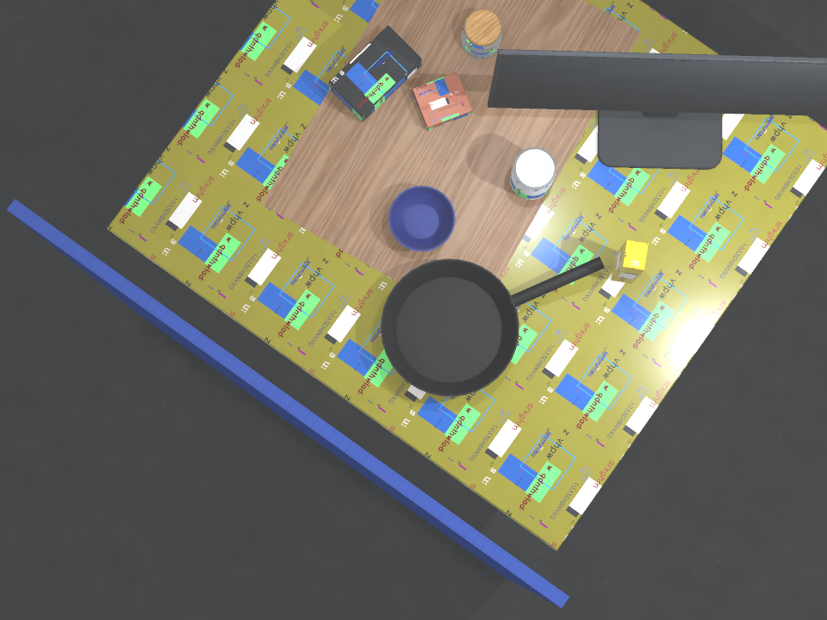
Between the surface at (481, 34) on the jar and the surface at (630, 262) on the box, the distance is 0.48 m.
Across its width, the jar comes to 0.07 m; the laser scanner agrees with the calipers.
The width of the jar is 0.07 m.
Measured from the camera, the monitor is 3.29 m away.
